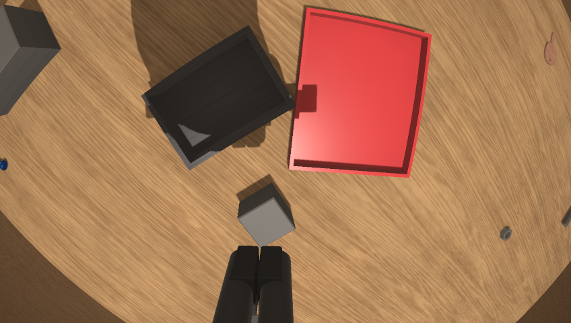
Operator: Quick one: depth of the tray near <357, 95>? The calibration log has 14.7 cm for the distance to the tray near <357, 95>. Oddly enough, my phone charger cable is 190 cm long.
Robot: 14.7 cm
